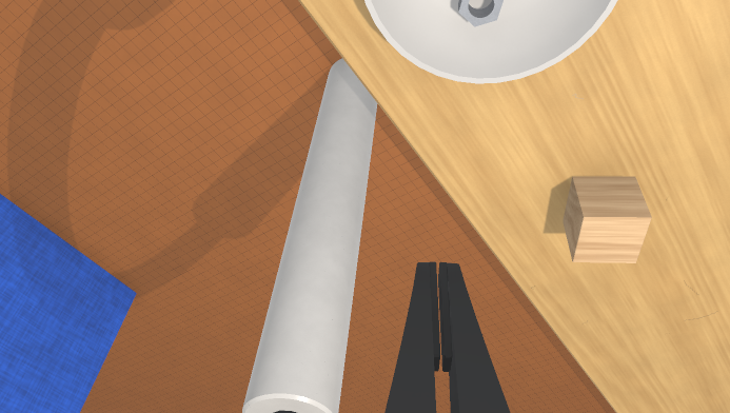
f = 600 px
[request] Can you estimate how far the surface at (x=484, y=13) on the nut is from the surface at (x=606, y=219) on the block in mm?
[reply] Roughly 138mm
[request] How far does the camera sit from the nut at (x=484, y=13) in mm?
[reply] Roughly 294mm
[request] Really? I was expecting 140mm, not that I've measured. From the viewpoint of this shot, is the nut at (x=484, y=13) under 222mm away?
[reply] No
